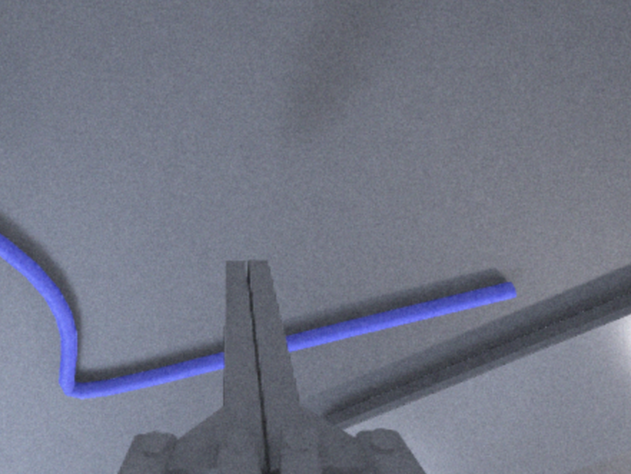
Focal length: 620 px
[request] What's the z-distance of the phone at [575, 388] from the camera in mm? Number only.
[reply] 252
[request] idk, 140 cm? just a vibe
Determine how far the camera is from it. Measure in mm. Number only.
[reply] 252
